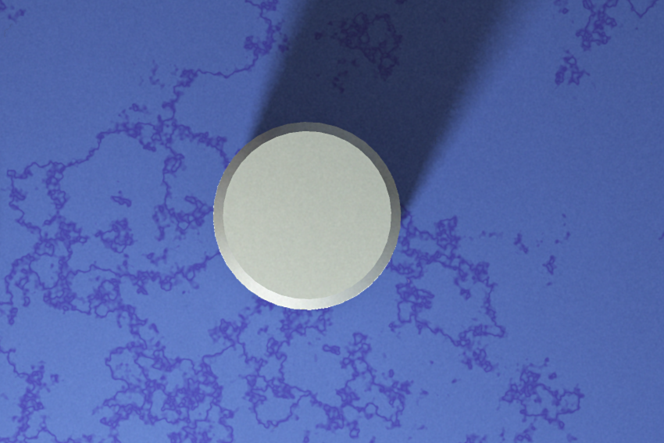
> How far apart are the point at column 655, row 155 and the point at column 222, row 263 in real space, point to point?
203 mm
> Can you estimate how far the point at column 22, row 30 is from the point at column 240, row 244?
181 mm
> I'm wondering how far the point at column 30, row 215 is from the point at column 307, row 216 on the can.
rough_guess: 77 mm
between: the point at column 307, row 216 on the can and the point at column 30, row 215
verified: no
167 mm
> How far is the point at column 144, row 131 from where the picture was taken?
808 mm
